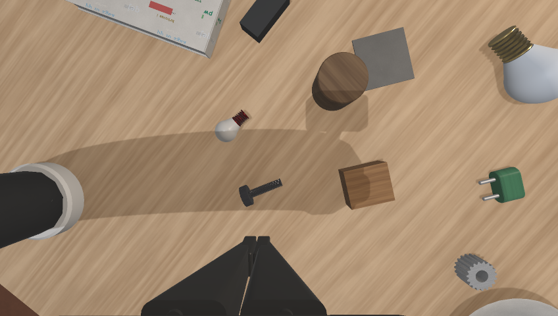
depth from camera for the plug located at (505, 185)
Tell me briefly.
Roughly 27.6 centimetres from the viewpoint.

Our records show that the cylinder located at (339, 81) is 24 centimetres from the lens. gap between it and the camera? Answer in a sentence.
The depth is 24 centimetres.

